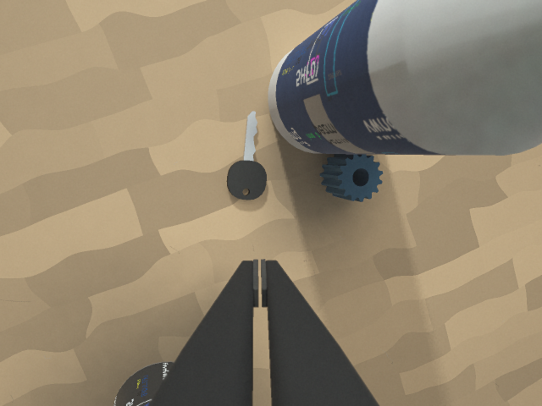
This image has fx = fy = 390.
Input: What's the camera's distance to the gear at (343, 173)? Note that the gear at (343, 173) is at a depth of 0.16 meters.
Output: That's given as 0.16 meters.
